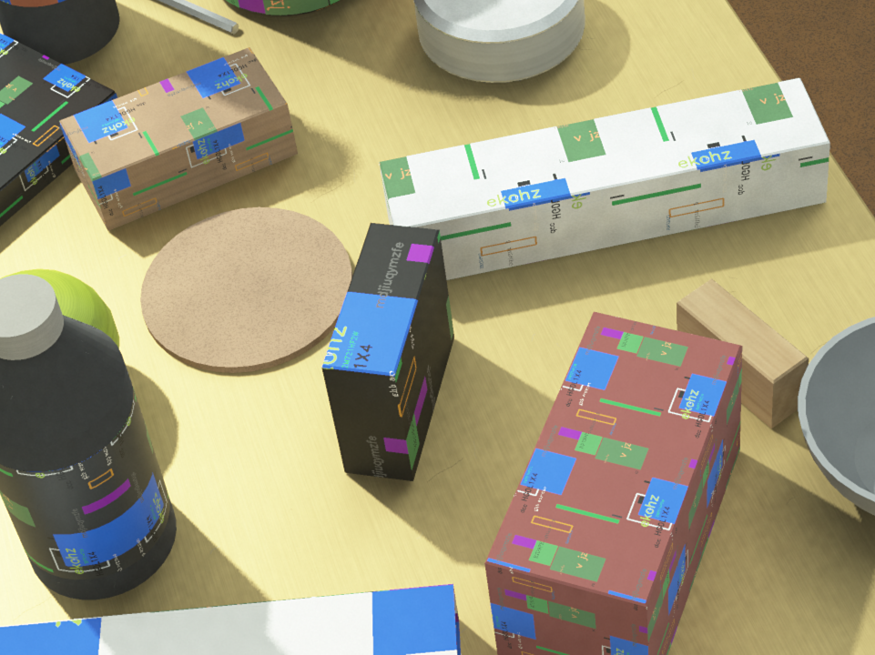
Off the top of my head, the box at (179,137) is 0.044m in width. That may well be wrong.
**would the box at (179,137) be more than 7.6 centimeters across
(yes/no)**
no

